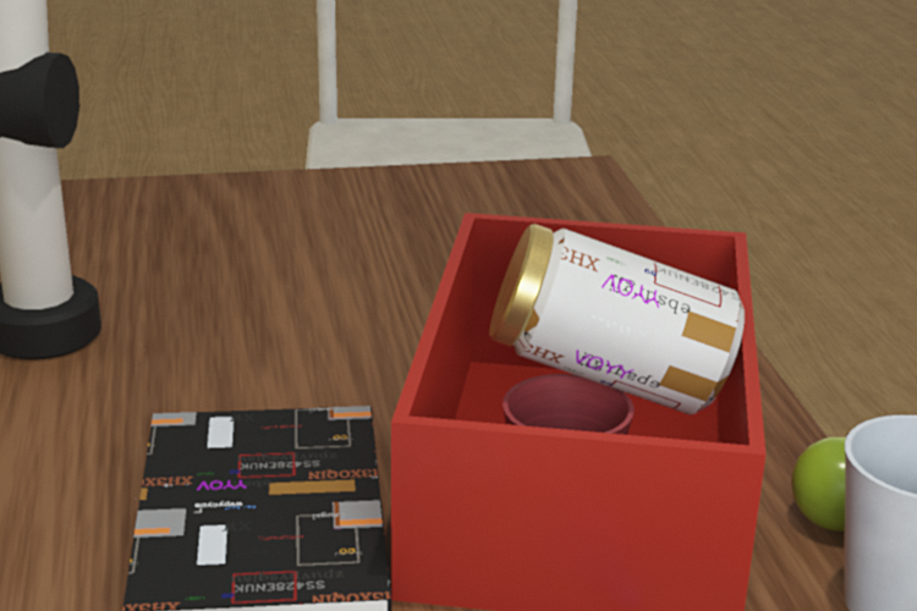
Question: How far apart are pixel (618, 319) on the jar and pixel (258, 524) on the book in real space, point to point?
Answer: Around 247 millimeters.

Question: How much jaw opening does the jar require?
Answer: Around 79 millimeters.

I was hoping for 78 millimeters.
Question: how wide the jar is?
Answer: Around 79 millimeters.

